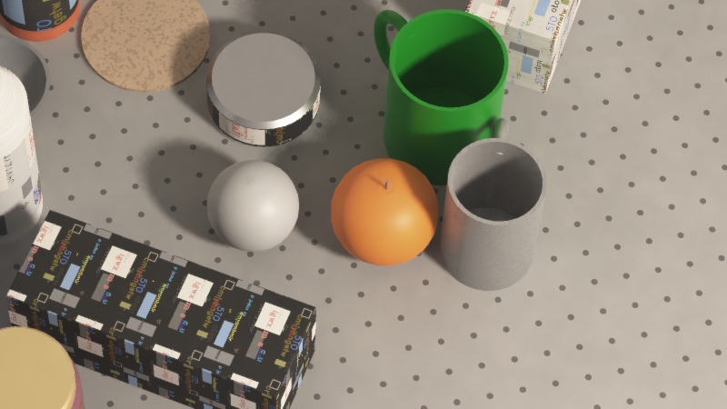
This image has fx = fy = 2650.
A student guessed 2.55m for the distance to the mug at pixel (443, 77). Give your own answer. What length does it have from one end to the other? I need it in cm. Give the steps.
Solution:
Distance ~ 193.8 cm
Opposite edges: (440, 10), (443, 184)
Size in the image = sqrt((443 - 440)**2 + (184 - 10)**2) = 174 px
Actual size = distance * size in the image / focal length = 193.8 * 174 / 2650 = 12.7 cm
